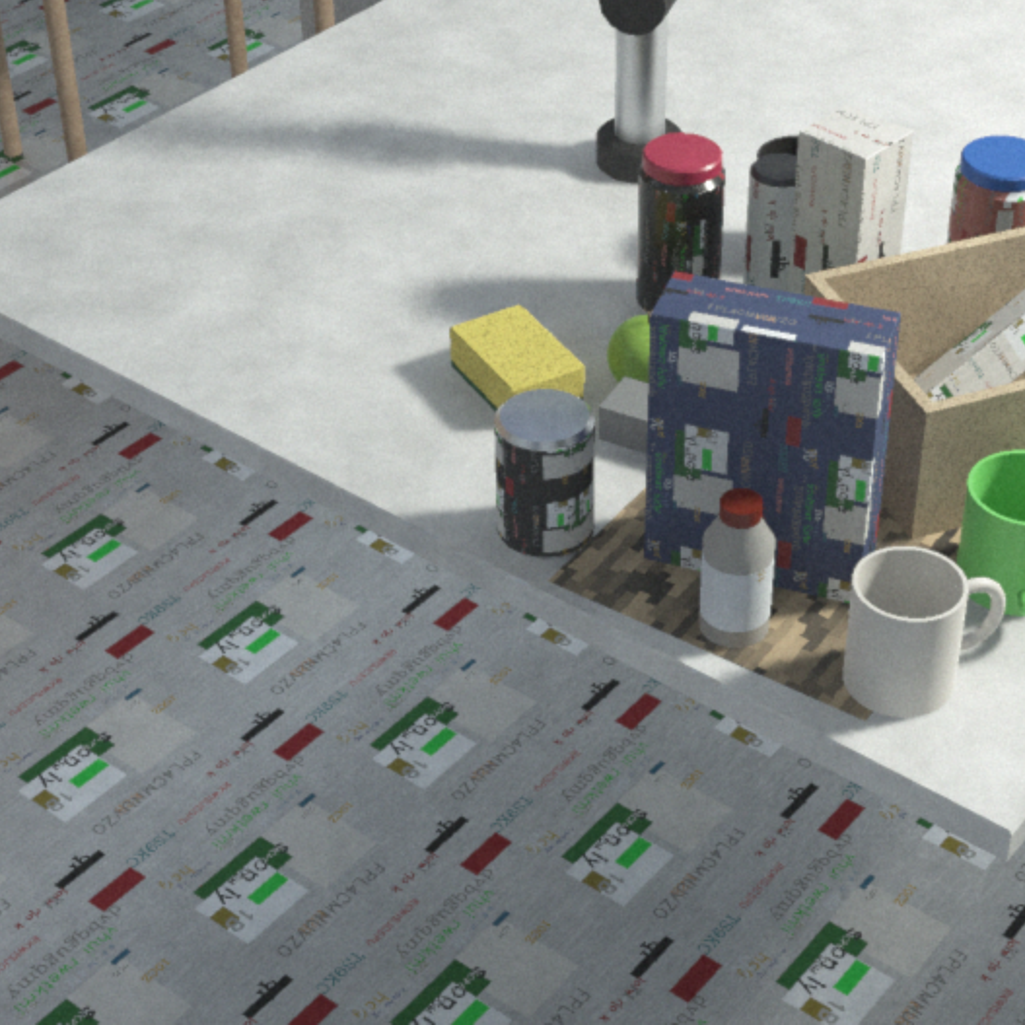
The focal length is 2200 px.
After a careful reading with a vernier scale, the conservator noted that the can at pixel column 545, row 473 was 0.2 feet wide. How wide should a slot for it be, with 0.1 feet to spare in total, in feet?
0.3 feet

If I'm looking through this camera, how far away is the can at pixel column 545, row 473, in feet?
4.5 feet

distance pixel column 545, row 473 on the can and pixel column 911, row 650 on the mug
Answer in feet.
0.8 feet

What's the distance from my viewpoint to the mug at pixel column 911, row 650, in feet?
4.2 feet

